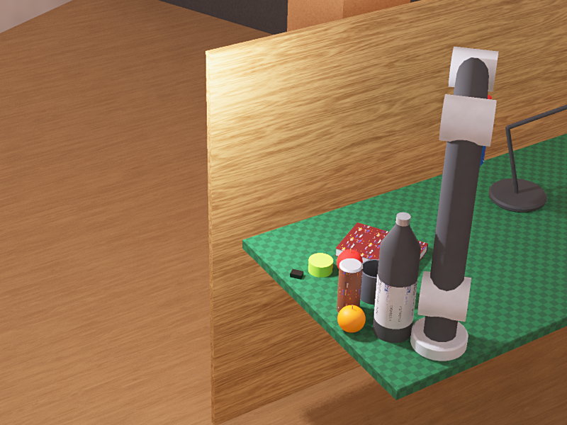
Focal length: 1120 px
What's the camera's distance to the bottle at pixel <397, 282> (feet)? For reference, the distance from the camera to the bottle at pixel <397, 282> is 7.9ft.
7.9ft
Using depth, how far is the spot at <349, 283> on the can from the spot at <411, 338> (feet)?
0.6ft
